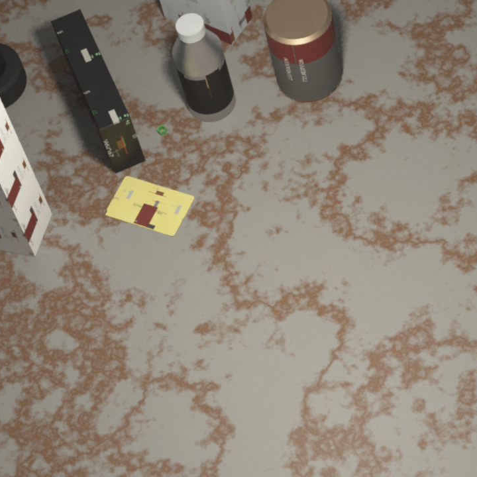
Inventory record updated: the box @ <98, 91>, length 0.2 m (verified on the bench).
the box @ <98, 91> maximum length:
0.2 m
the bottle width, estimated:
0.06 m
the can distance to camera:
2.08 m
